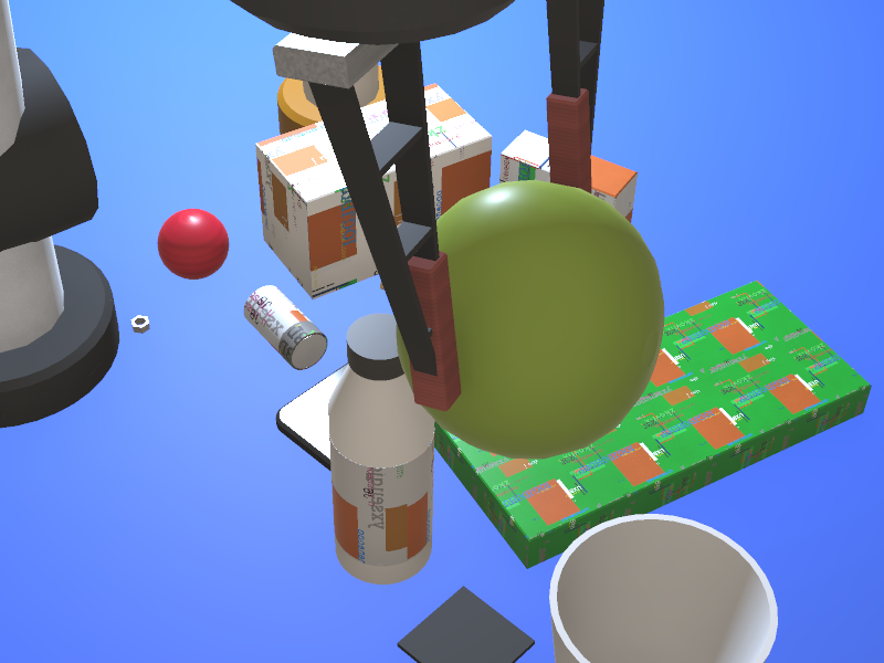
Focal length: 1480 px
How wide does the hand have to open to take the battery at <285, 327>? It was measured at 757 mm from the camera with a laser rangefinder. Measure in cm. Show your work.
Distance from the camera ≈ 75.7 cm (given)
Opposite edges: (270, 342), (300, 312)
Apparent size = √((300 - 270)² + (342 - 312)²) = 42 px
True size = distance from the camera × apparent size / focal length = 75.7 × 42 / 1480 = 2.1 cm
